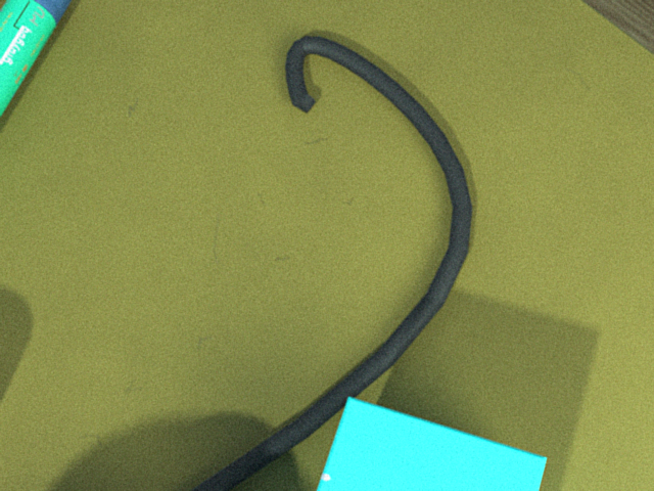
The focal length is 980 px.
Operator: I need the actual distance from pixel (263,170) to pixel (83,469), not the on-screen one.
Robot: 107 mm.
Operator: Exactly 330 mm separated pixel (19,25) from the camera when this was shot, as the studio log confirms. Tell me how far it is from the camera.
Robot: 330 mm.
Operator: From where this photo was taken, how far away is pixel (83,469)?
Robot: 282 mm.
